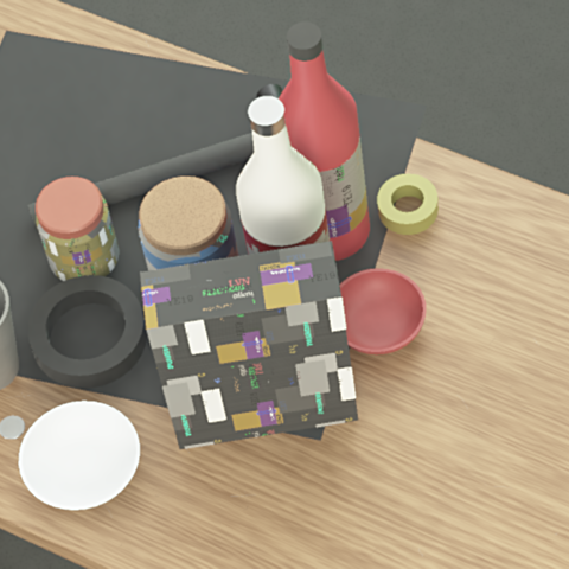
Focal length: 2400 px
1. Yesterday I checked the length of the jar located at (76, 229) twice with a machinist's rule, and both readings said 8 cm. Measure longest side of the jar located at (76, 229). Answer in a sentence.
The answer is 8 cm.
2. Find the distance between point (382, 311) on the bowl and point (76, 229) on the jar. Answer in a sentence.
It comes to 25 cm.
